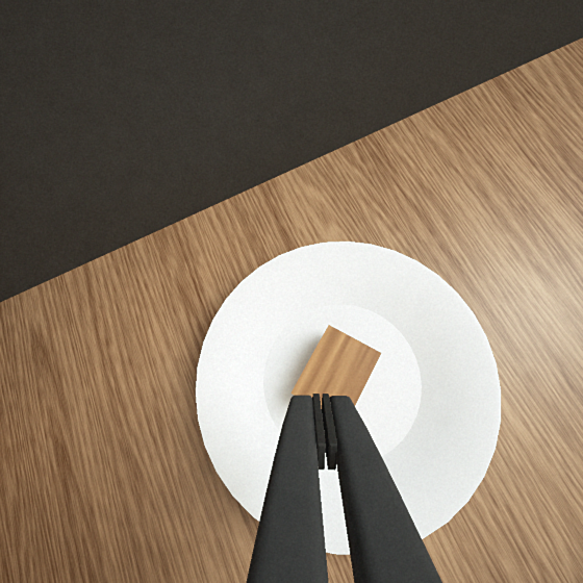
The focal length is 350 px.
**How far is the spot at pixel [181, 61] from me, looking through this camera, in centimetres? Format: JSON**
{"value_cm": 14.3}

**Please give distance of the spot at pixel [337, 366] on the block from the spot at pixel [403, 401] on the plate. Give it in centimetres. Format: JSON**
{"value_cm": 4.3}

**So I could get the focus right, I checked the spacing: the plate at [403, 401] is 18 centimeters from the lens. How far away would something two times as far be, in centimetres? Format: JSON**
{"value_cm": 36}

